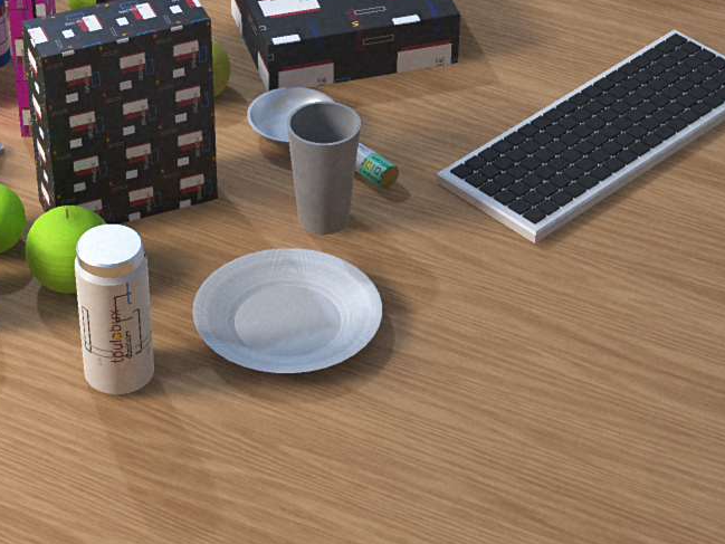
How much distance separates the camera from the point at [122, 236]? 1.97 meters
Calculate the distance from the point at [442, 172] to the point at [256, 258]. 0.22 meters
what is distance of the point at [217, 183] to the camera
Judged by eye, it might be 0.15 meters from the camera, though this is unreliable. 2.27 meters
